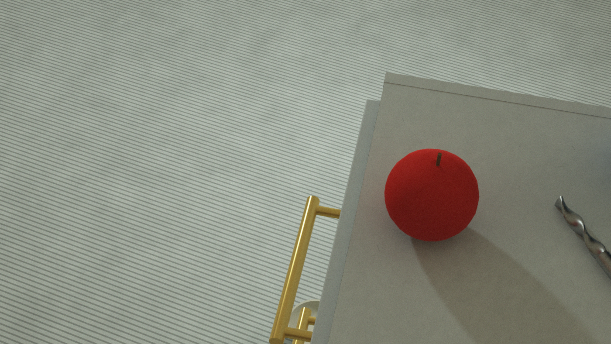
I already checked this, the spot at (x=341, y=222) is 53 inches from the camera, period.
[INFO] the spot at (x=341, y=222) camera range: 53 inches
